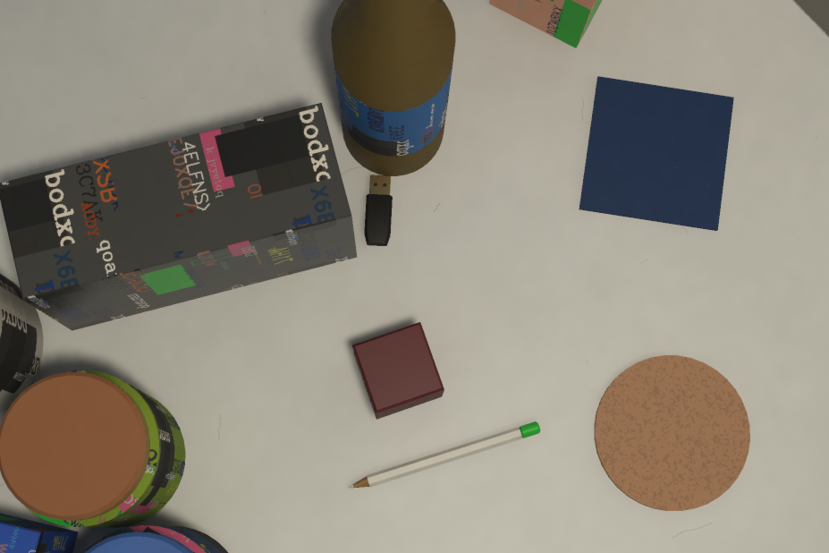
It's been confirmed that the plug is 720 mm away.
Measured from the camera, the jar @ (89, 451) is 600 mm away.
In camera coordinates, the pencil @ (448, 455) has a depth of 703 mm.
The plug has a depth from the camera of 720 mm.
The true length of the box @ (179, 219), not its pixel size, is 167 mm.
